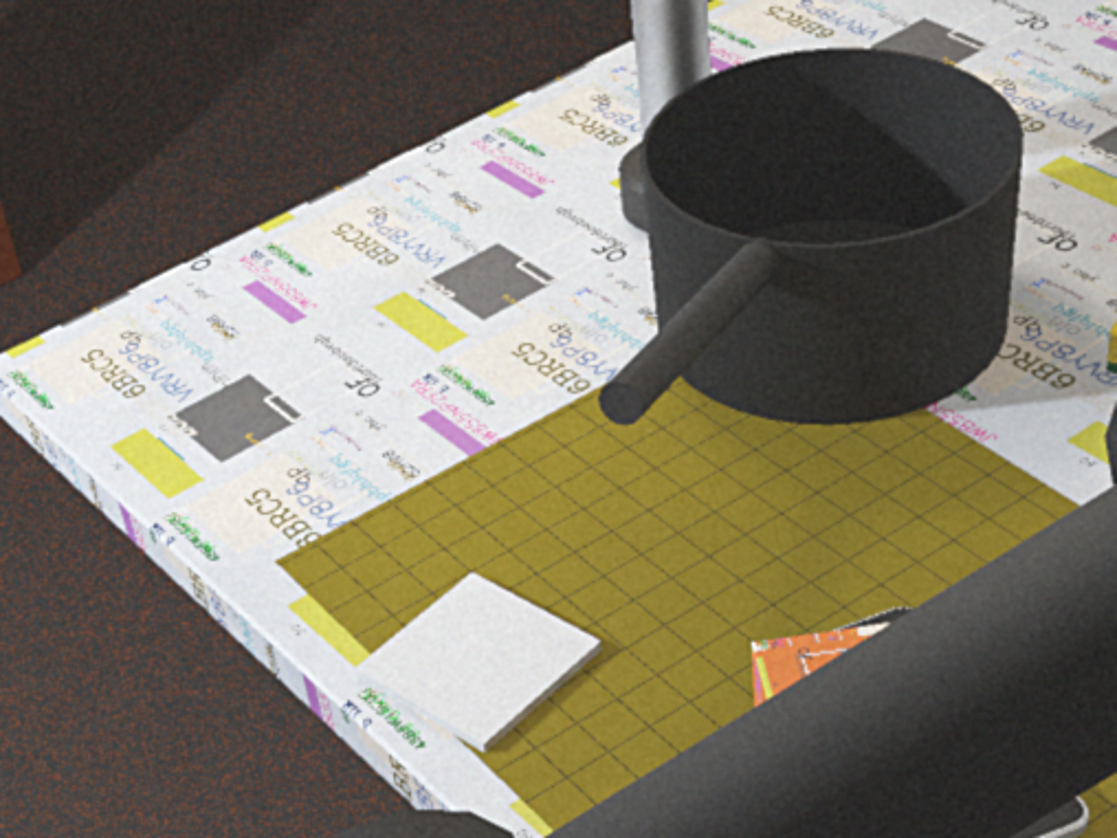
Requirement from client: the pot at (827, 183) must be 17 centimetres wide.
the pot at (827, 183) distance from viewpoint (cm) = 128
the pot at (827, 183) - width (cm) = 19
